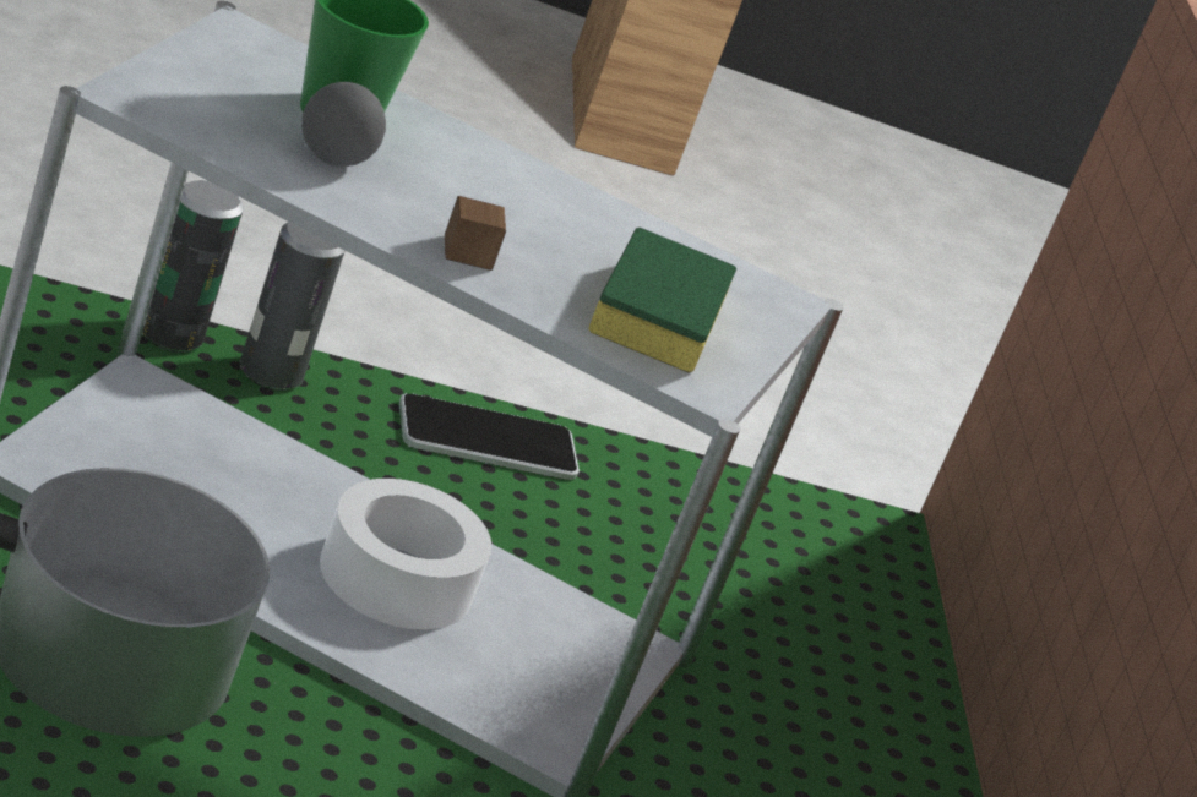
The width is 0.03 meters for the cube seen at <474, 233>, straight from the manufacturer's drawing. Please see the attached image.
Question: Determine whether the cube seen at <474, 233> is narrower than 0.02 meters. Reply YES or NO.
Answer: NO

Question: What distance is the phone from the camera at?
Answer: 1.91 meters

